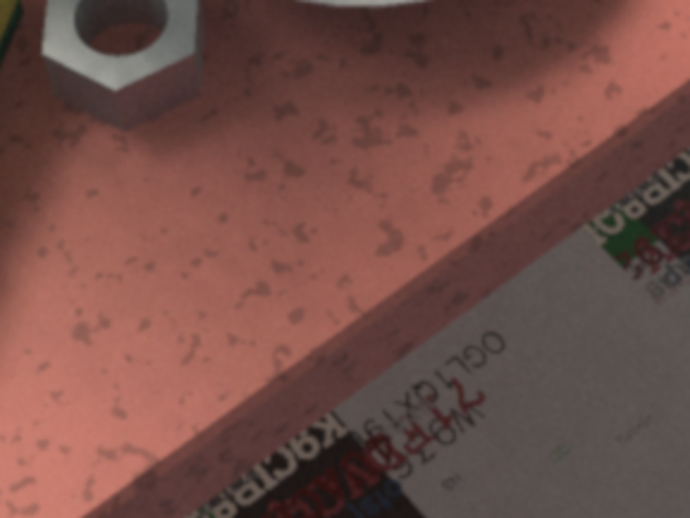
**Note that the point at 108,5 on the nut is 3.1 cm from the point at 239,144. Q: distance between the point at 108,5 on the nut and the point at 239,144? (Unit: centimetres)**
3.1 cm.

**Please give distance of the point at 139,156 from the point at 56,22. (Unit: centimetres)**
2.4 cm.

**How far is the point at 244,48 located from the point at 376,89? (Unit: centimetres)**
2.2 cm.

